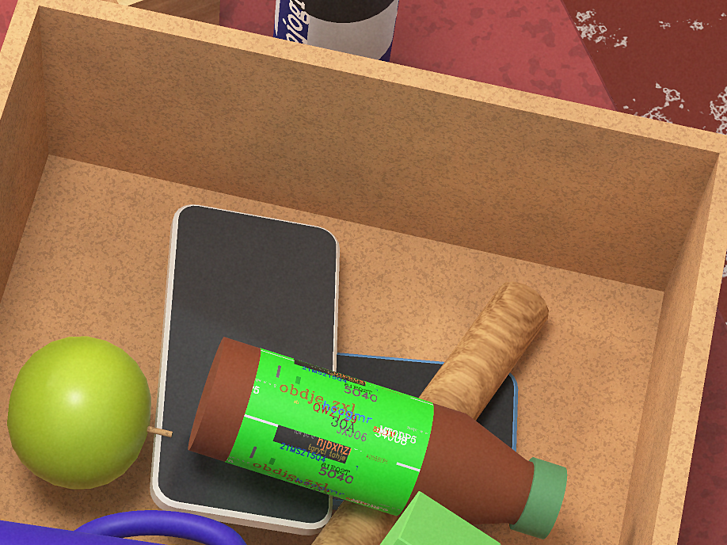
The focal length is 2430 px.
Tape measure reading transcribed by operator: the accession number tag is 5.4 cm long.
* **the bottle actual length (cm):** 15
